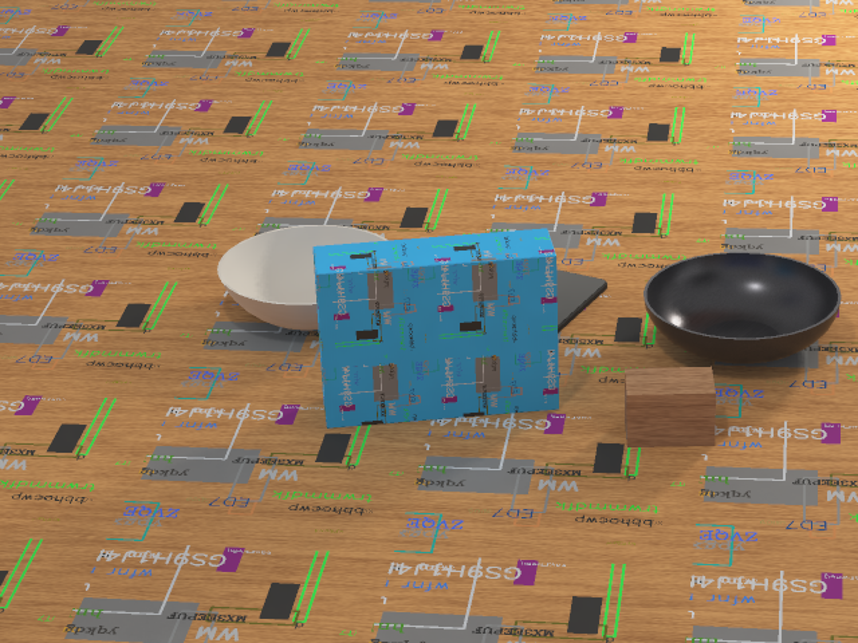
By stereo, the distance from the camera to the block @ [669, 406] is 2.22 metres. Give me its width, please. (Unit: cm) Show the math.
Distance ≈ 222.0 cm (your figure)
Opposite edges: (625, 407), (715, 407)
Apparent size = 715 − 625 = 90 px
Focal length ≈ 2460 px
True size = distance × apparent size / focal length = 222.0 × 90 / 2460 = 8.1 cm
